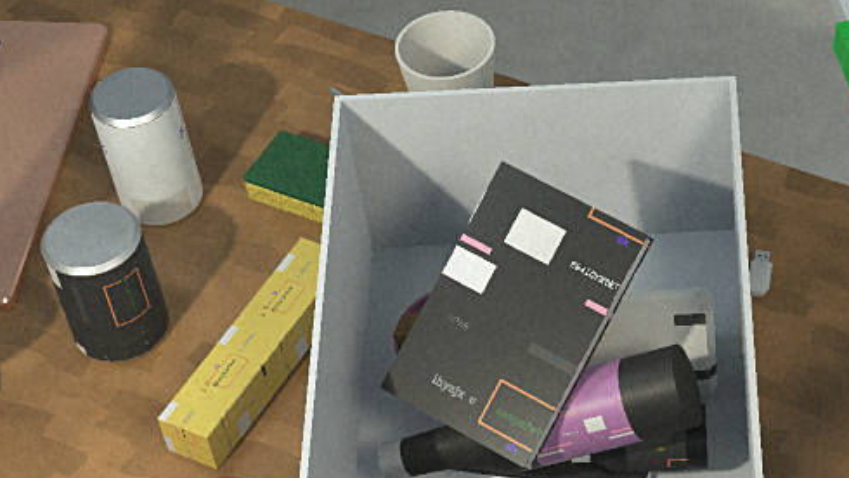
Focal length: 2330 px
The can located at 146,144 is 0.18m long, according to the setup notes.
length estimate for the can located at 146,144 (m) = 0.18
